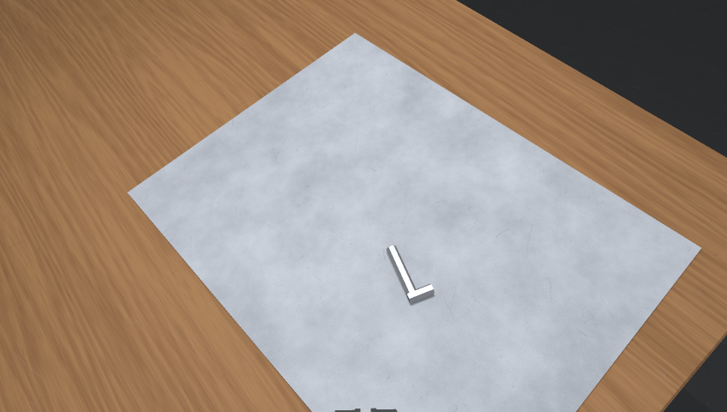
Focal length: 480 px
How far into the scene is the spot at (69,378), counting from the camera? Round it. 0.41 meters.
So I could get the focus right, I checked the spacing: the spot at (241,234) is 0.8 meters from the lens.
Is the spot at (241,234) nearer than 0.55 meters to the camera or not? No.
